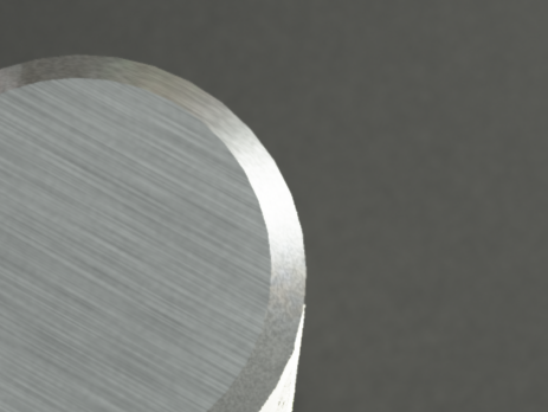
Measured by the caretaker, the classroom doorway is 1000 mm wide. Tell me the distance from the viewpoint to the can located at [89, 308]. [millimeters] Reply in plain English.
Measured from the camera, the can located at [89, 308] is 260 mm away.
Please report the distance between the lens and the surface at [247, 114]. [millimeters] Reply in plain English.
The camera sees the surface at [247, 114] at a depth of 405 mm.
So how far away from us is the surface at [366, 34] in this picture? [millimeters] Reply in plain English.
Along the camera's viewing axis, the surface at [366, 34] is 408 mm out.
